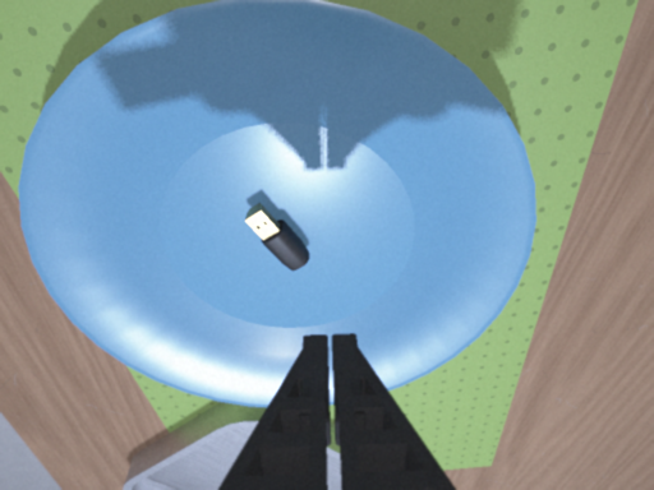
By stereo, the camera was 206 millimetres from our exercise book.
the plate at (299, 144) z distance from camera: 154 millimetres.
